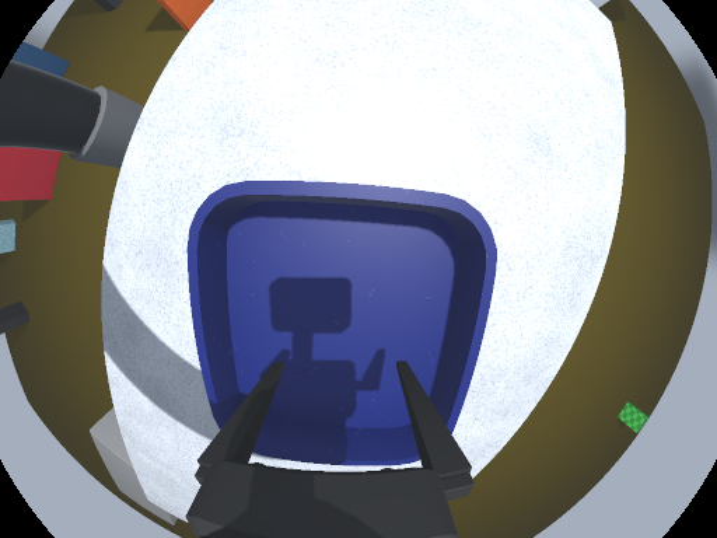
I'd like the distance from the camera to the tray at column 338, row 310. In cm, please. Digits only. 18.2
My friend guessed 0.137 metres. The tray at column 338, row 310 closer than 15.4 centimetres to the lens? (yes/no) No
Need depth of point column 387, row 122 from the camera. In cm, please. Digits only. 16.2
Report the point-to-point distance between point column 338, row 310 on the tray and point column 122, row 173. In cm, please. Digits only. 25
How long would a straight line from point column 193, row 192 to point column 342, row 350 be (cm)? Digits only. 17.3
